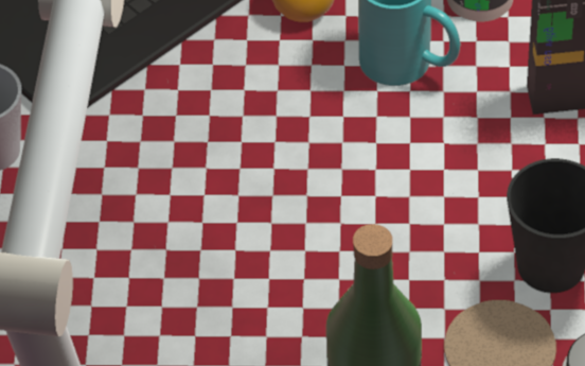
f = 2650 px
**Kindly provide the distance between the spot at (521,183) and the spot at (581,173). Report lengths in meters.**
Looks like 0.05 m.

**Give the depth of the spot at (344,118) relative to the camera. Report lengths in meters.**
That's 2.46 m.

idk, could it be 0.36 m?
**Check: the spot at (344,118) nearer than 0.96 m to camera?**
no

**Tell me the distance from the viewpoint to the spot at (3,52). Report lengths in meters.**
Roughly 2.51 m.

